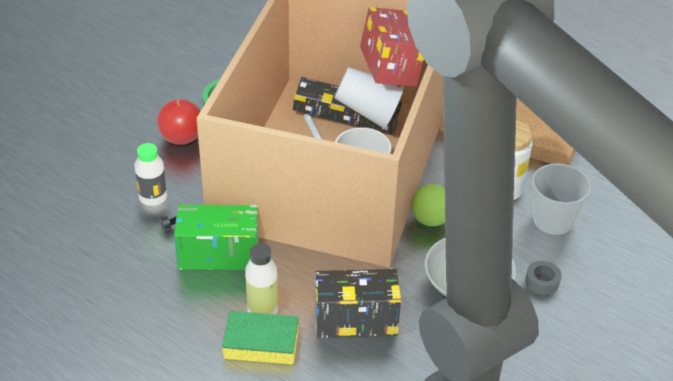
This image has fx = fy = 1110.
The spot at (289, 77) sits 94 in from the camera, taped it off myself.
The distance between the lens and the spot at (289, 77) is 94 in.
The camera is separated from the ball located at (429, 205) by 80 in.
